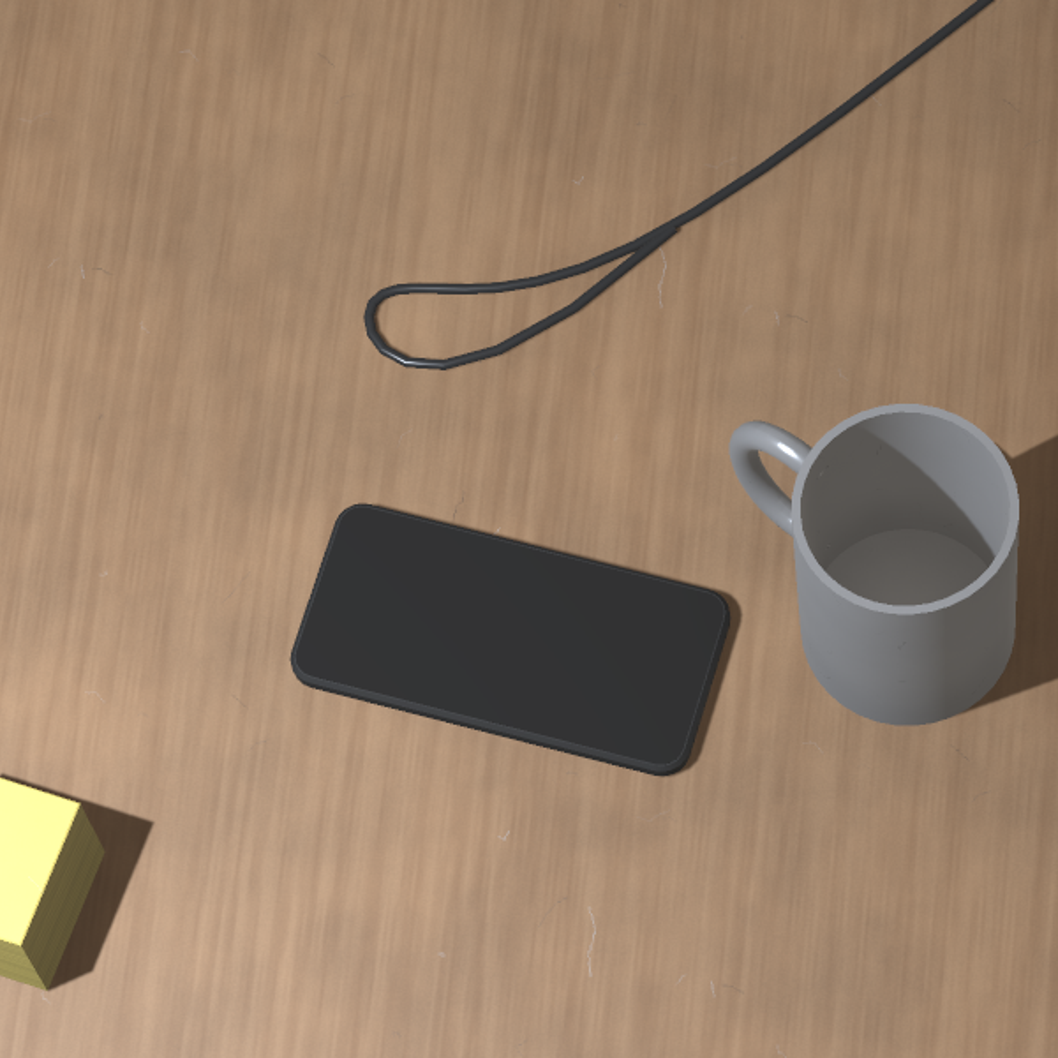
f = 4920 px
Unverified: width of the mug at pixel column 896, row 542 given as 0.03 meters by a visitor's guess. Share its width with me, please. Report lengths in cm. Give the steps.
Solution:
Distance from the camera ≈ 163.7 cm
Opposite edges: (797, 589), (1017, 505)
Apparent span = √((1017 - 797)² + (589 - 505)²) = 235 px
True span = distance from the camera × apparent span / focal length = 163.7 × 235 / 4920 = 7.8 cm
